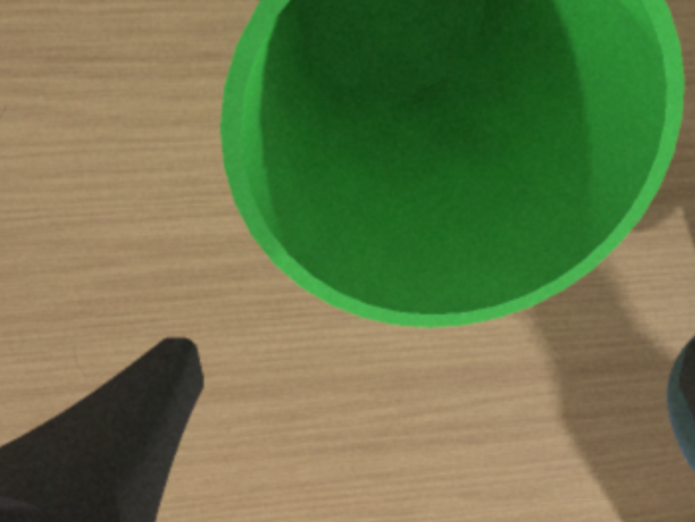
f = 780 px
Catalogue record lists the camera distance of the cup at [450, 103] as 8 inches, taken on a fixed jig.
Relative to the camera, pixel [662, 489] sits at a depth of 13 inches.
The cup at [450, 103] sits 8 inches from the camera.
